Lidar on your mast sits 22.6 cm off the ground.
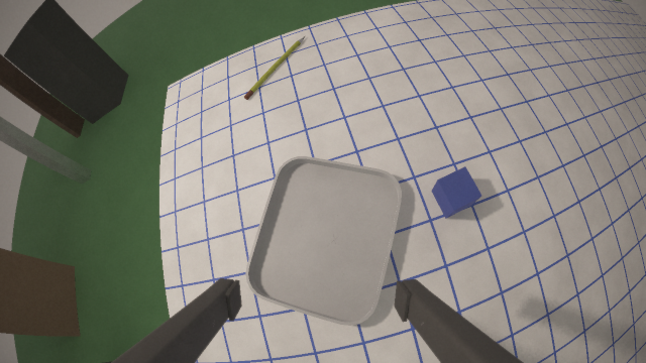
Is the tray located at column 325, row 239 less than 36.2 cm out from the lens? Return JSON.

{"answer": true}

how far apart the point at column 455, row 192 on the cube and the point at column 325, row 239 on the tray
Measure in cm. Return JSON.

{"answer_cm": 12.7}

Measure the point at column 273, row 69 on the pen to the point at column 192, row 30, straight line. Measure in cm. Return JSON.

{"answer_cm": 245.1}

